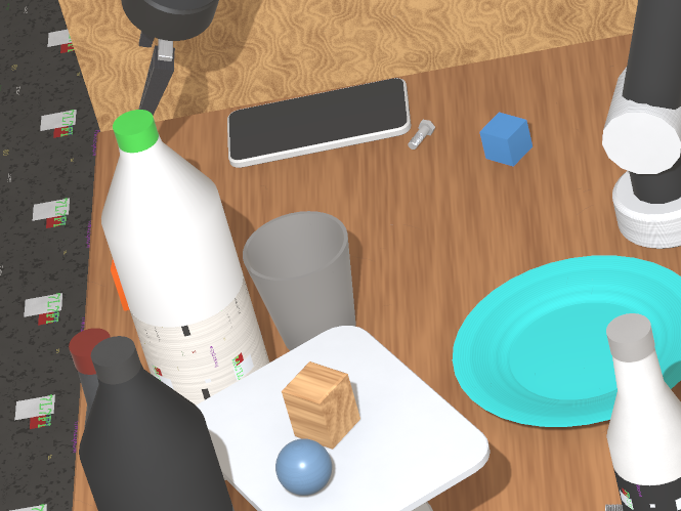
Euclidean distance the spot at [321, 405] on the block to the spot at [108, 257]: 1.6 feet
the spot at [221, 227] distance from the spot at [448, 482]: 0.9 feet
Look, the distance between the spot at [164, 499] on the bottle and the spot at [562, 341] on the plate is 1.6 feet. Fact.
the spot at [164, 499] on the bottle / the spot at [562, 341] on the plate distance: 1.6 feet
